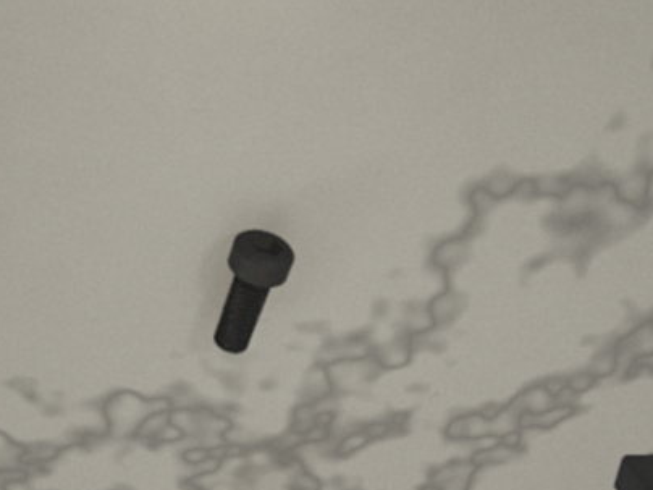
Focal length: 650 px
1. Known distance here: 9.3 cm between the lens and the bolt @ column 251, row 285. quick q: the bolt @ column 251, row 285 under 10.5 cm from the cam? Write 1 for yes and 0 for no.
1
